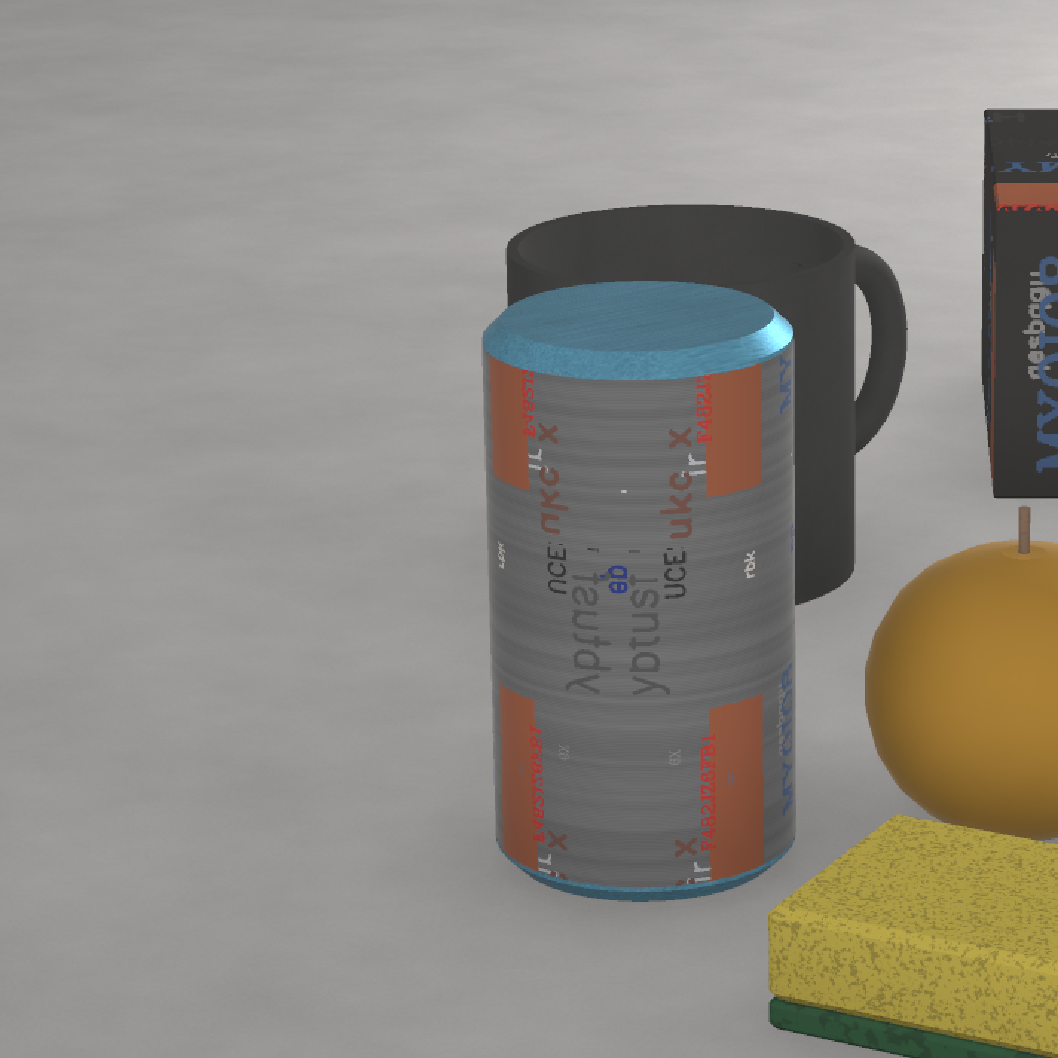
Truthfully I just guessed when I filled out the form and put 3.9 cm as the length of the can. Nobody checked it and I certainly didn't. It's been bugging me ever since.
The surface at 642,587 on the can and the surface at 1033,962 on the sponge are 12.4 cm apart.
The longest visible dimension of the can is 13.4 cm.
